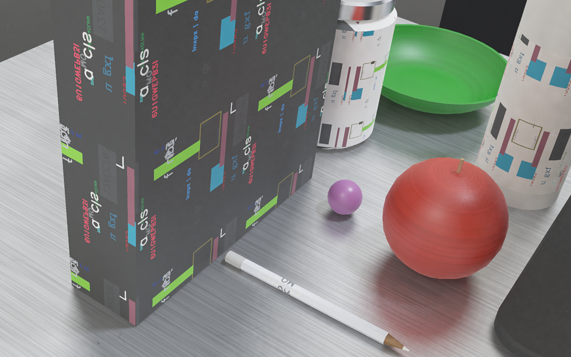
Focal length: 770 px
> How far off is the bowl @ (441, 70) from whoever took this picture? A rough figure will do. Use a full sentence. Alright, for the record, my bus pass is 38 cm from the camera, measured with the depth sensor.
Along the camera's viewing axis, the bowl @ (441, 70) is 75 cm out.
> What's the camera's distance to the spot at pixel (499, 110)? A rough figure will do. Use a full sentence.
The spot at pixel (499, 110) sits 57 cm from the camera.
